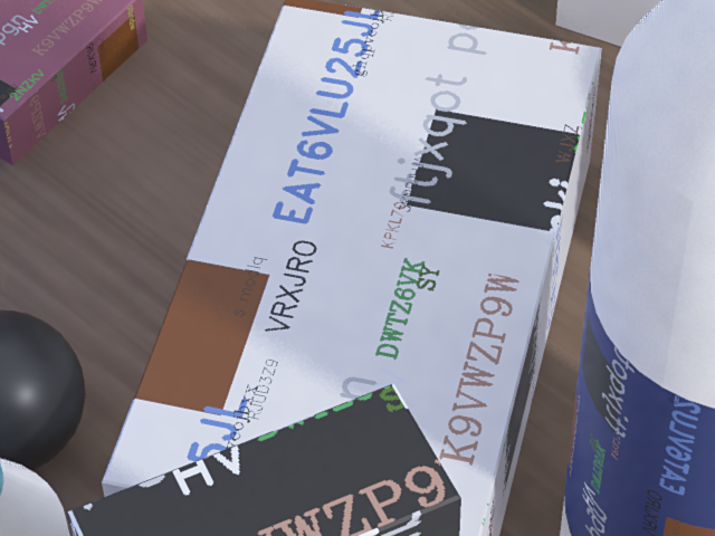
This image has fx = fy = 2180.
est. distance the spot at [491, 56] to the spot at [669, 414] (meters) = 0.231
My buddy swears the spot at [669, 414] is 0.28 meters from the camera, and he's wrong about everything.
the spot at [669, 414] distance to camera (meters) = 0.594
